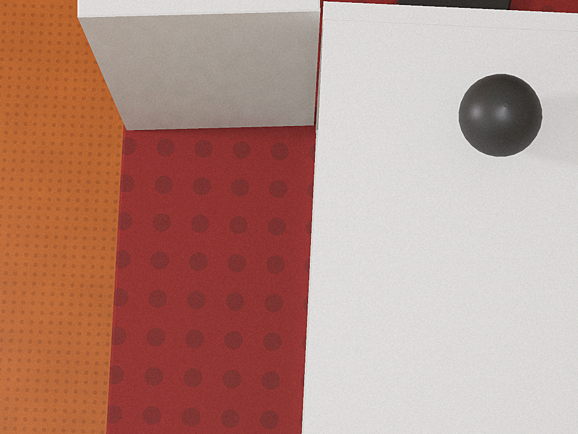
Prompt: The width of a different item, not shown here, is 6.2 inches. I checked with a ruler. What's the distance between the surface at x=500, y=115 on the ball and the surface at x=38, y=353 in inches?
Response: 45.2

